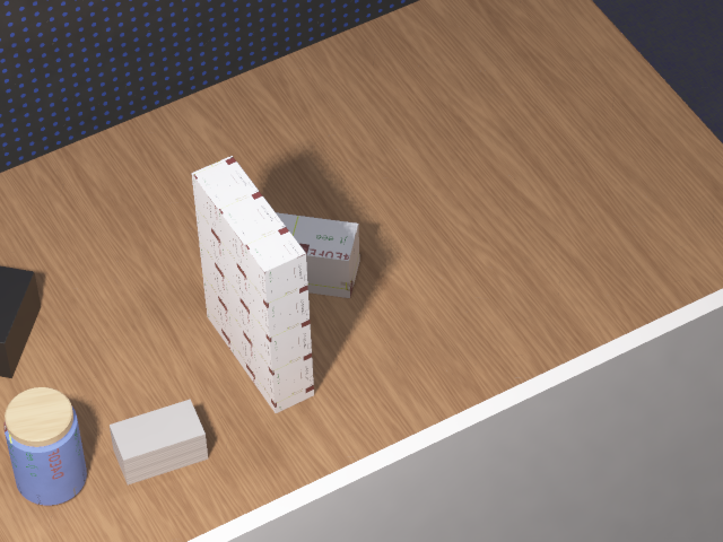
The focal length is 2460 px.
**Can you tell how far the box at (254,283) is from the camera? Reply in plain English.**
2.92 m.

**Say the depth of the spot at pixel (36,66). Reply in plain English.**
Looks like 3.42 m.

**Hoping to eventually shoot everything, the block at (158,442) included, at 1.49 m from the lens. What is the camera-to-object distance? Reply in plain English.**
It's roughly 2.99 m from the lens.

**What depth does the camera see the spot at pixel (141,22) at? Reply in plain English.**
3.47 m or so.

